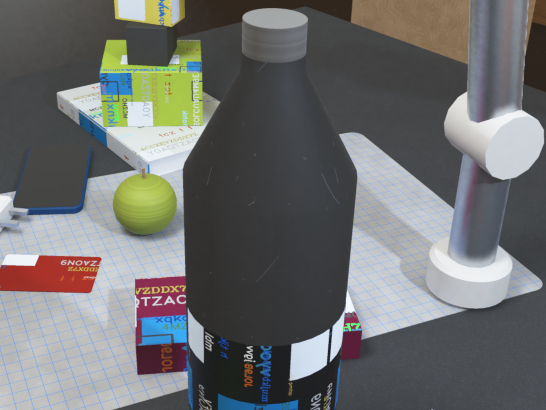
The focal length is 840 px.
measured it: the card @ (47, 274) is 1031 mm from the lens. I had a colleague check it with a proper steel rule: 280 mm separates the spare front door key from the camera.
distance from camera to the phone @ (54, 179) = 1215 mm.
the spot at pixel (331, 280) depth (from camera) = 592 mm.
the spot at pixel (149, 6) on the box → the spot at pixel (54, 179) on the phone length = 301 mm.
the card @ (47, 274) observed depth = 1031 mm.
